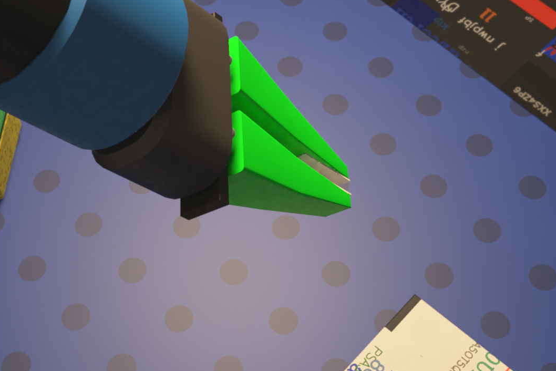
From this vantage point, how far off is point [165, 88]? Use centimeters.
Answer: 34.2 cm.
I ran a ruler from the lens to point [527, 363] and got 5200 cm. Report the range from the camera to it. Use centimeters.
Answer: I think there's been a mix-up: it looks like 67.8 cm, not 5200 cm.
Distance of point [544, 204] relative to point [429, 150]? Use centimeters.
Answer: 9.4 cm.
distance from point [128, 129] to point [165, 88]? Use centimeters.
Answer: 2 cm.
